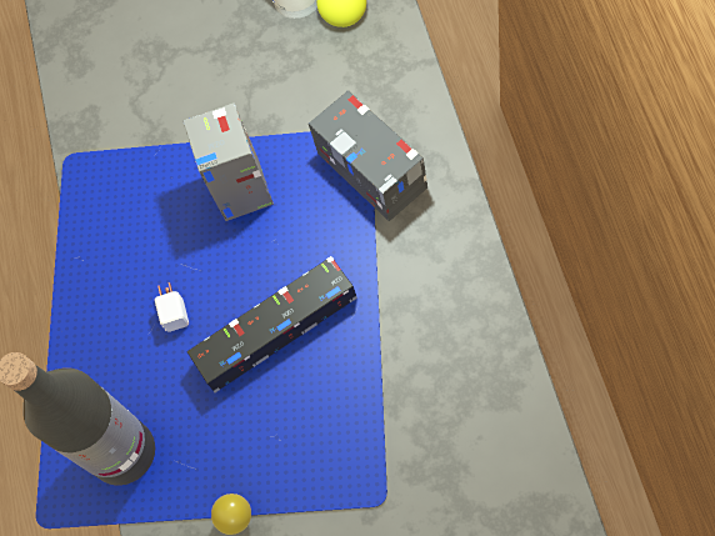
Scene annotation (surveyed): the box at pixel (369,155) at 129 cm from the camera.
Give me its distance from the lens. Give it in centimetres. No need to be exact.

129 cm.

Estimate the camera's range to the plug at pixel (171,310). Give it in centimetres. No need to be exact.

Around 129 cm.

